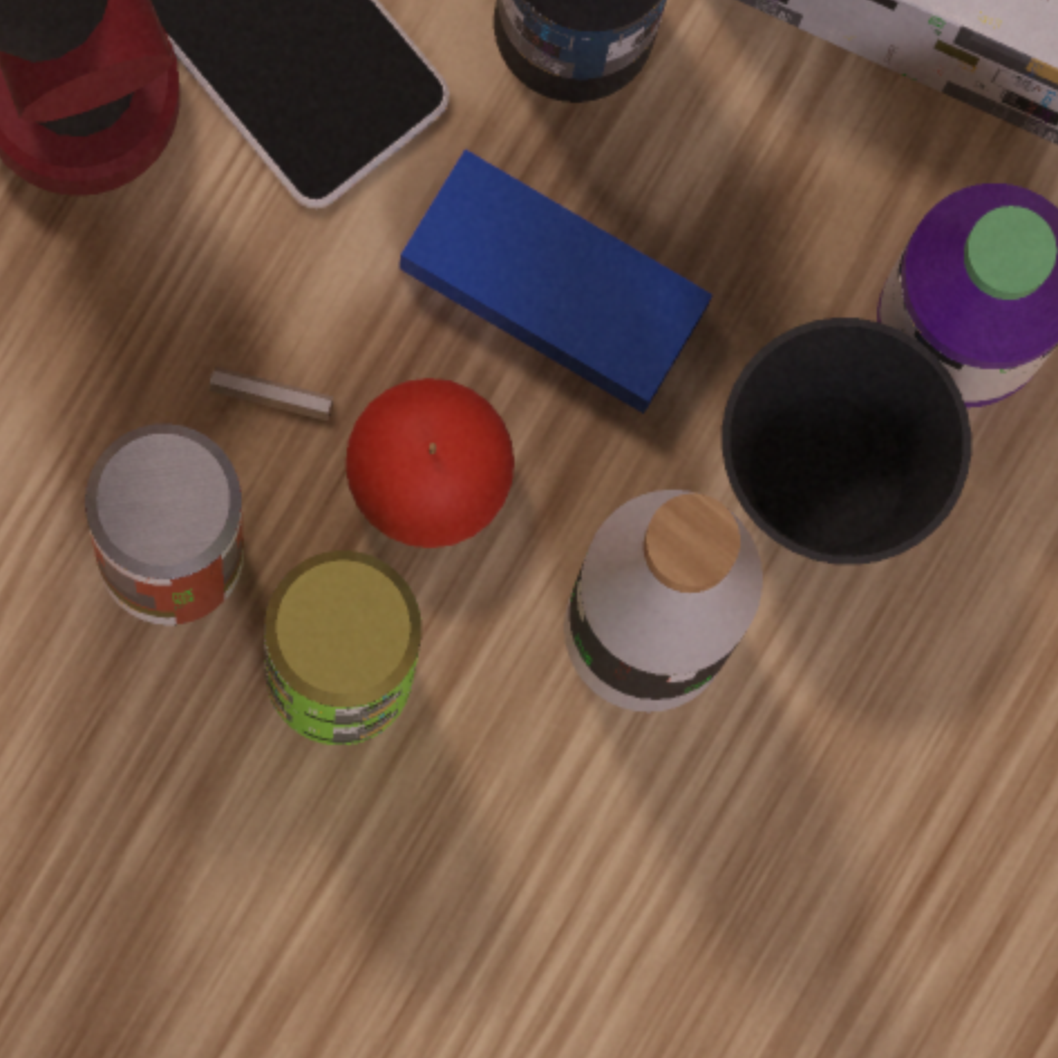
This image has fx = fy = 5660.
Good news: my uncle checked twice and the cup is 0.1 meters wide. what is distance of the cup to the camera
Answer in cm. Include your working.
Actual span ≈ 10.0 cm, as given
Edge pixels: (723, 441), (969, 441)
Span in the image = 969 − 723 = 246 px
Depth = focal length × actual span ÷ span in the image = 5660 × 10.0 ÷ 246 = 230.1 cm
